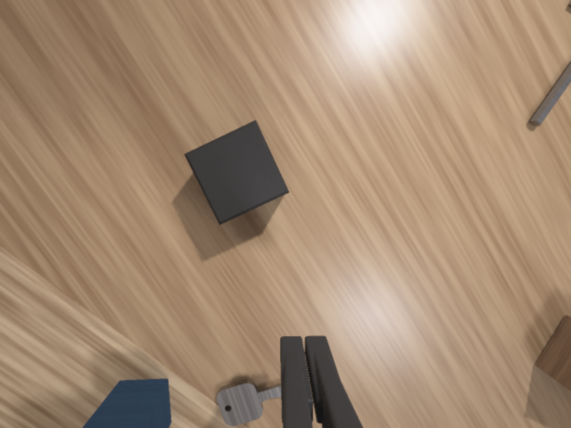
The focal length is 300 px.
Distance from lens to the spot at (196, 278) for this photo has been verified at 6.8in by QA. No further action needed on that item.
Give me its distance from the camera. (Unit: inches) The distance from the camera to the spot at (196, 278) is 6.8in.
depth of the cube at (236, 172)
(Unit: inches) The distance between the lens and the cube at (236, 172) is 5.2in.
